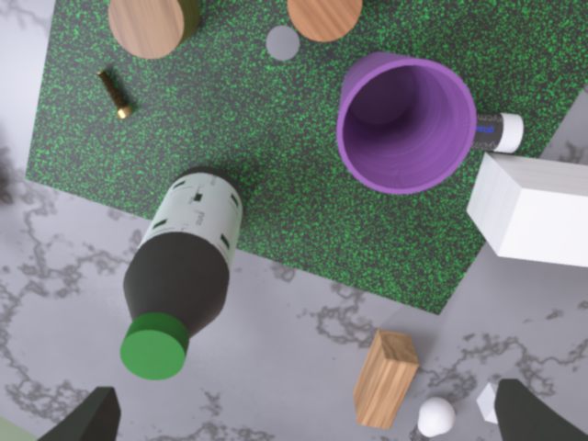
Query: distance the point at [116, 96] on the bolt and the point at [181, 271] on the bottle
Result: ~152 mm
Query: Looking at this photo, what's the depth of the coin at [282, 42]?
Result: ~343 mm
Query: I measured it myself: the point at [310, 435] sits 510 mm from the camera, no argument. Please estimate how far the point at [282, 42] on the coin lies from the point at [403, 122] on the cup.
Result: ~97 mm
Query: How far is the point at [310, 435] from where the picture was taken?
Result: 510 mm
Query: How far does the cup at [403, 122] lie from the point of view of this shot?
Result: ~352 mm
